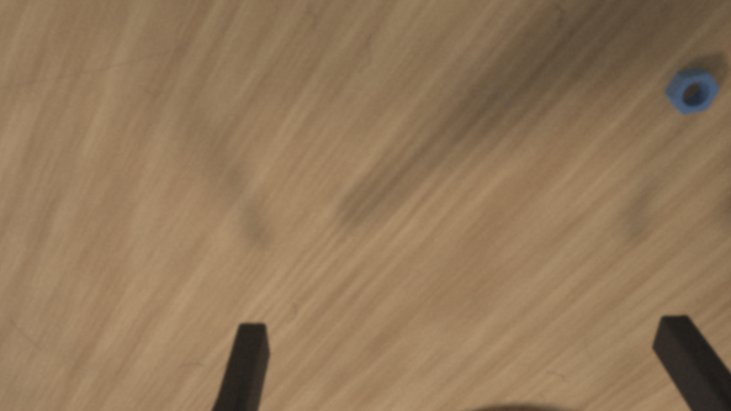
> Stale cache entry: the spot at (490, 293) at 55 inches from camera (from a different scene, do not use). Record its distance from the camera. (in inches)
~7 inches.
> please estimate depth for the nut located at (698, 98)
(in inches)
~6 inches.
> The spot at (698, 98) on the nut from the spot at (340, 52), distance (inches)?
~4 inches.
